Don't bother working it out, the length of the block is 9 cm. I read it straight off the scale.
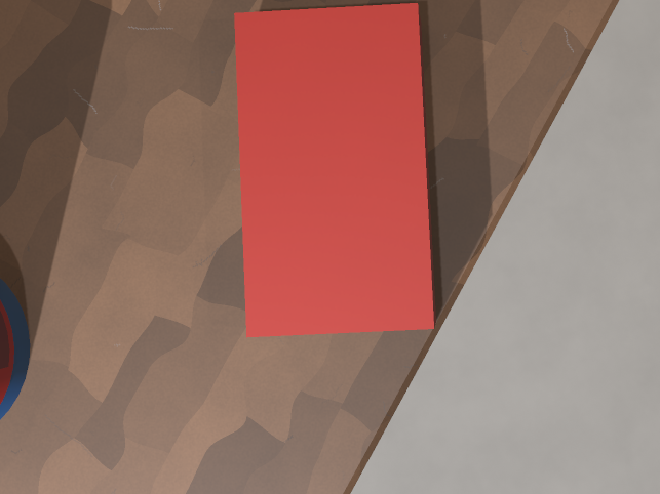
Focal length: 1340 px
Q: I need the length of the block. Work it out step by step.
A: True size ≈ 9.0 cm (given)
So the length is 9.0 cm.
